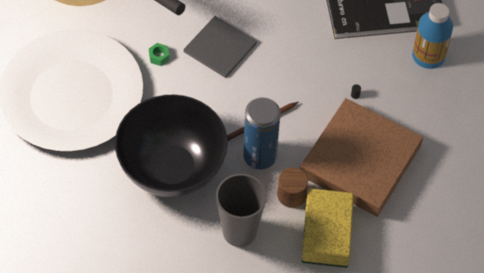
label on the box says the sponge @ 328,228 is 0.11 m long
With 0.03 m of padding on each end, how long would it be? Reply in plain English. Going by the figure you gave, it's 0.17 m.
